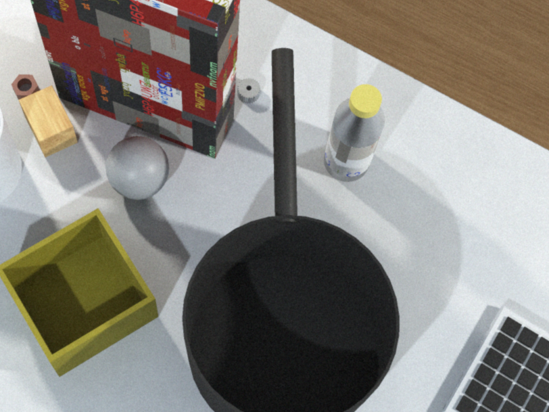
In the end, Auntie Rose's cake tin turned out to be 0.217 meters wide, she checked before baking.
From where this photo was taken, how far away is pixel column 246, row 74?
The camera is separated from pixel column 246, row 74 by 1.196 meters.
